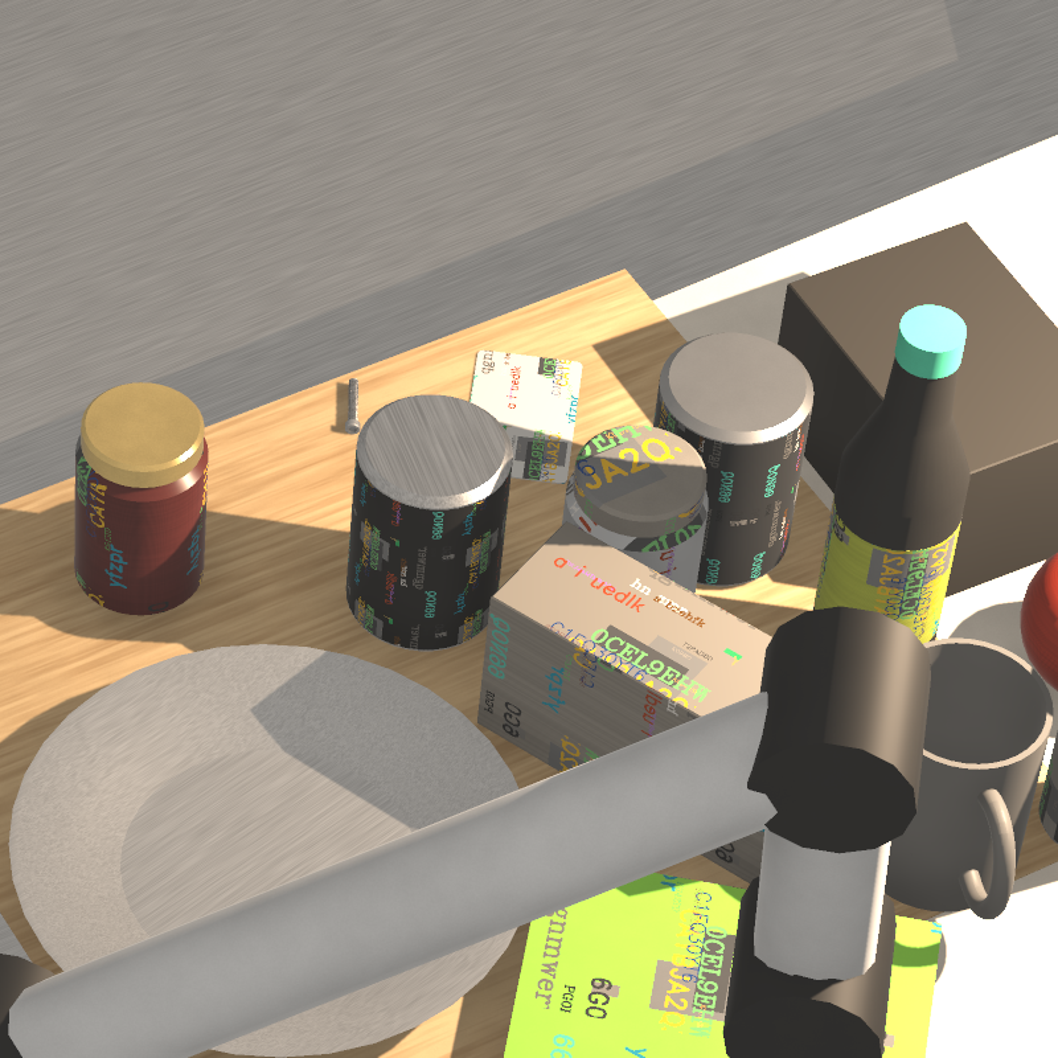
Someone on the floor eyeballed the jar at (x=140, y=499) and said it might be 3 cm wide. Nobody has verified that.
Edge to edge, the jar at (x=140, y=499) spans 6 cm.
